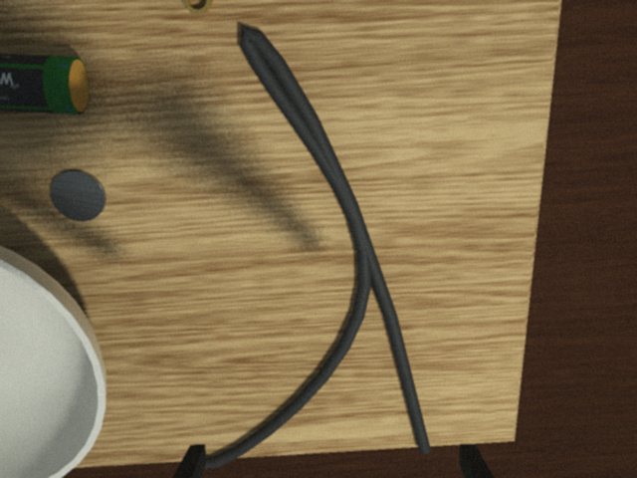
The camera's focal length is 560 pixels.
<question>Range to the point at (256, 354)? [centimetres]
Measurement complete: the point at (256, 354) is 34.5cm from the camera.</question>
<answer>34.5 centimetres.</answer>
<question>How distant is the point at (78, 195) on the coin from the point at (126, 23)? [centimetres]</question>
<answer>Approximately 9.3 centimetres.</answer>
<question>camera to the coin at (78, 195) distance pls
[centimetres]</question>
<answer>Approximately 29.8 centimetres.</answer>
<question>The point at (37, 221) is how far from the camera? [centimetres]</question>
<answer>Approximately 30.7 centimetres.</answer>
